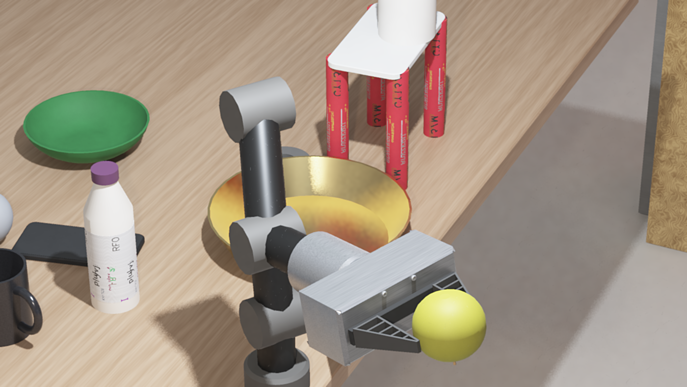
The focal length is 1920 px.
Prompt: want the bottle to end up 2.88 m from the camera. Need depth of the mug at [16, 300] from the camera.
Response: The mug at [16, 300] sits 2.08 m from the camera.

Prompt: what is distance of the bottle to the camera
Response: The range from the camera to the bottle is 2.1 m.

